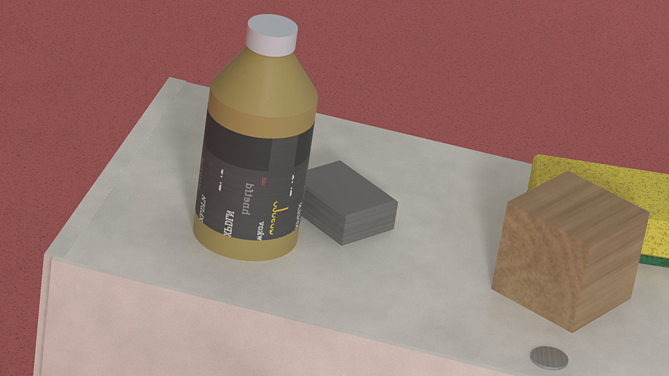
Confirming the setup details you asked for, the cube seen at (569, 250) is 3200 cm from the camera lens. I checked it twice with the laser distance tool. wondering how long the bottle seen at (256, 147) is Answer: about 15 cm
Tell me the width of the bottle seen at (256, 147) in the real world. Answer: about 6 cm
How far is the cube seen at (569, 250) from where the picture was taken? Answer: I think there's been a mix-up: it looks like 158 cm, not 3200 cm.
